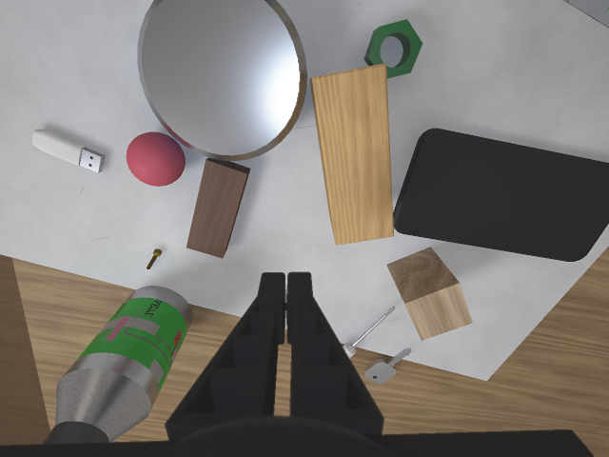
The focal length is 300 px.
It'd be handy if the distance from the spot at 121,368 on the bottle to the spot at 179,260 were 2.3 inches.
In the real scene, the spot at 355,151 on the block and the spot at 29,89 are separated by 7.9 inches, point to point.
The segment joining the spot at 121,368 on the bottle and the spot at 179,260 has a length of 3.2 inches.
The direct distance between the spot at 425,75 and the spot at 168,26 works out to 5.6 inches.
